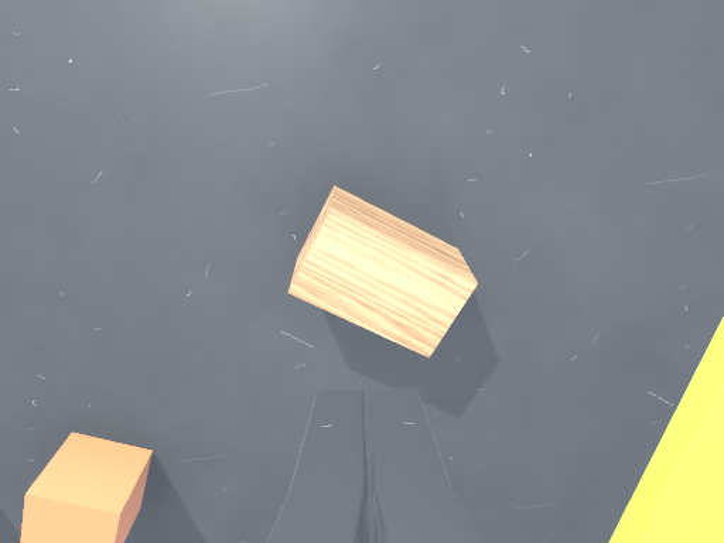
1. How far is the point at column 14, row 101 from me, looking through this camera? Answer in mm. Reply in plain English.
In camera coordinates, the point at column 14, row 101 has a depth of 199 millimeters.
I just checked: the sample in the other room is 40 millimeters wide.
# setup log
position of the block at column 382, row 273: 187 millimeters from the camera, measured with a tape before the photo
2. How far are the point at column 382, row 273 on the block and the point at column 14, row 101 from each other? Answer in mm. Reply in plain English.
Measured in 3D, the distance from the point at column 382, row 273 on the block to the point at column 14, row 101 is 156 millimeters.
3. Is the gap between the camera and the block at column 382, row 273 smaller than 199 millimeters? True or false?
true
